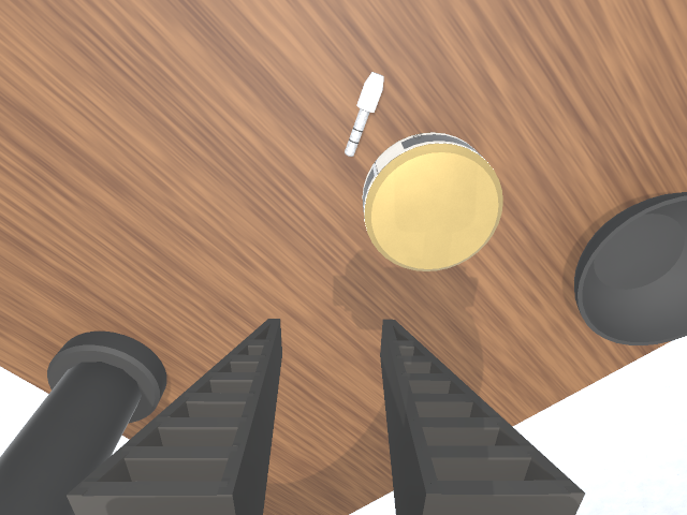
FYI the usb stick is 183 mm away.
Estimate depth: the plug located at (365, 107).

~253 mm

